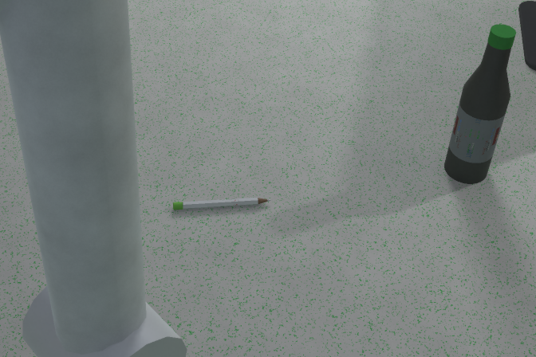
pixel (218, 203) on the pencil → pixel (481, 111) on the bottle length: 0.36 metres.
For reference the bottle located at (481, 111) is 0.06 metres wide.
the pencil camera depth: 0.97 metres.
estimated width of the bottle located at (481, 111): 0.06 metres.
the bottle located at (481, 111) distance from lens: 0.94 metres.
